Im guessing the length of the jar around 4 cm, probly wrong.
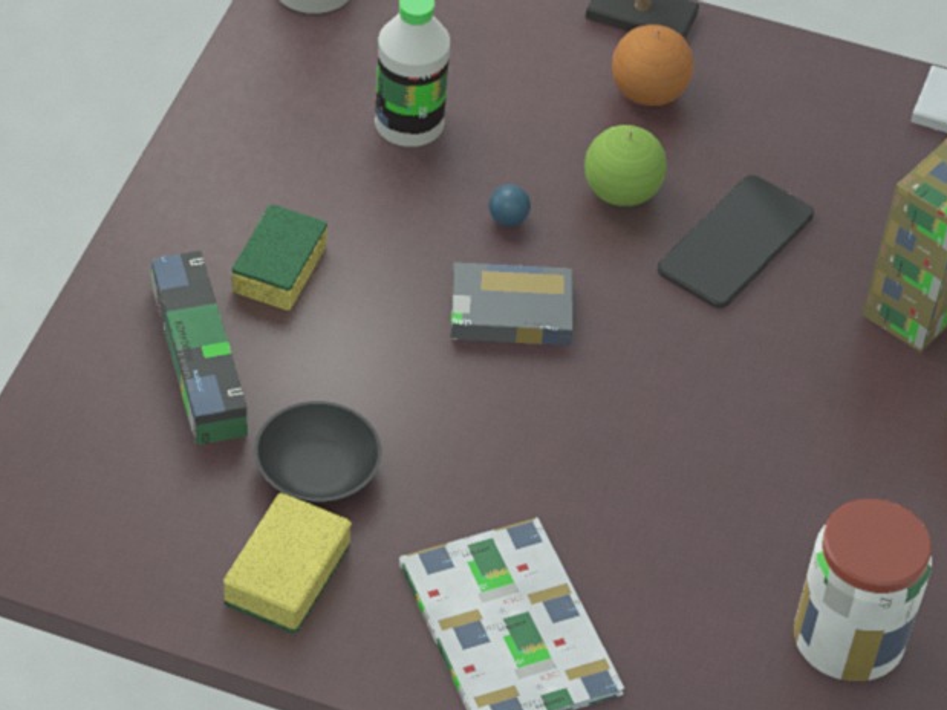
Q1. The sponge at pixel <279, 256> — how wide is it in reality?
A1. Around 6 cm, I'd say.

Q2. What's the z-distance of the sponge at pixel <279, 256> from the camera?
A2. Maybe 242 cm.

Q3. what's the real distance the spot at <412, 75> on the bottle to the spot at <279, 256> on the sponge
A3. The distance is about 21 cm.

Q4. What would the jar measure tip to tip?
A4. Probably 15 cm.

